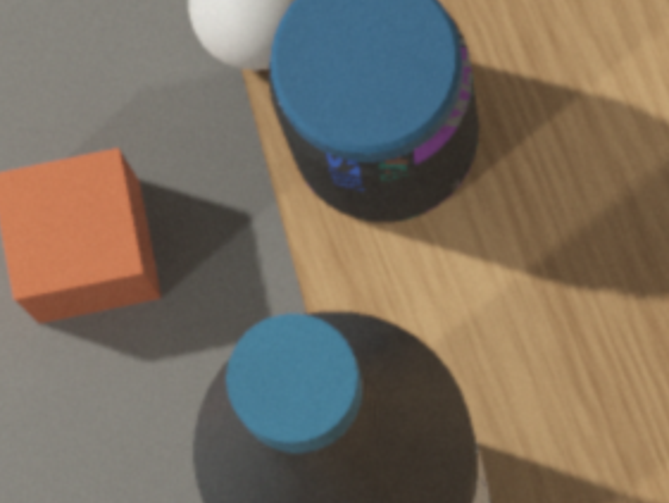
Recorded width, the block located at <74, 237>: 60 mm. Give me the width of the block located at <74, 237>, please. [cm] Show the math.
True size = 6.0 cm (given)
There's nothing to calculate: the width is 6.0 cm.
